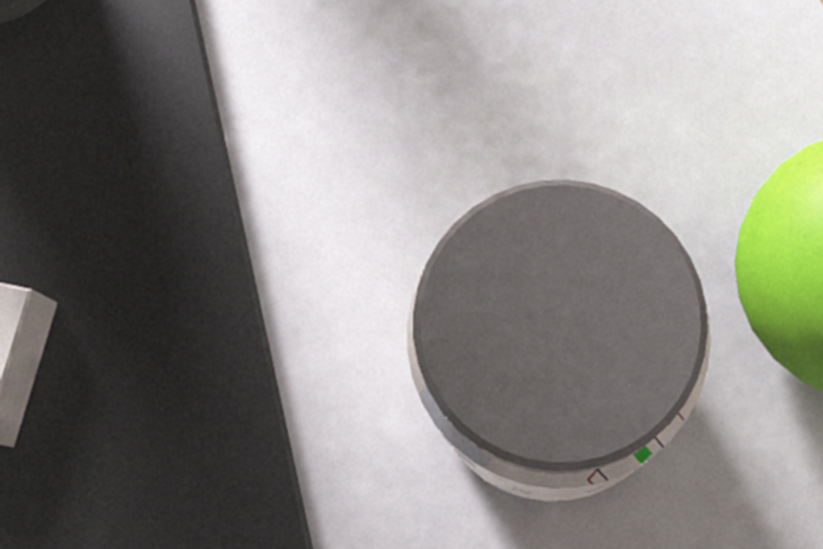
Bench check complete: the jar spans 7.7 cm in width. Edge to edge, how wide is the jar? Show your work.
Actual size ≈ 7.7 cm (as stated)
Answer: 7.7 cm
